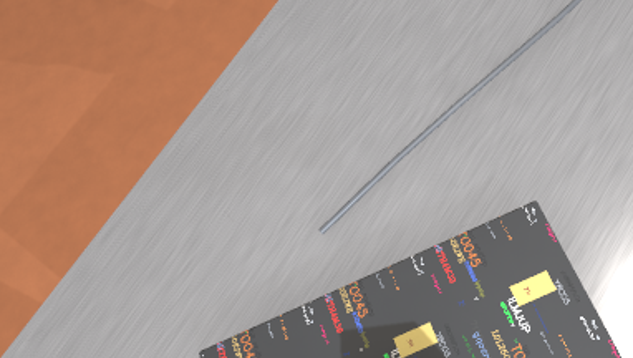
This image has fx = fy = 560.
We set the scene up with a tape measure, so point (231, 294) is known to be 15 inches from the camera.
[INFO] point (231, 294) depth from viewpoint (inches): 15
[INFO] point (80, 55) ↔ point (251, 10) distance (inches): 24
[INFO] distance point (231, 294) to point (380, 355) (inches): 5
